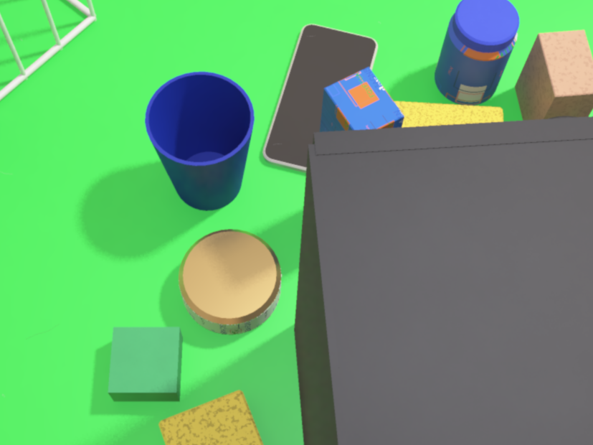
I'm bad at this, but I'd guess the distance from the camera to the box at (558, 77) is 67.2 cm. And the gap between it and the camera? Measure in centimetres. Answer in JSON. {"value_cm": 77.5}
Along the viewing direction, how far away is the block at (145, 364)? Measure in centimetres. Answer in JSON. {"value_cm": 71.9}
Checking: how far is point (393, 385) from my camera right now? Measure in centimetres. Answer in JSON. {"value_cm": 42.5}
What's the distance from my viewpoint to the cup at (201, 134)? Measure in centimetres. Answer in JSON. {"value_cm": 80.7}
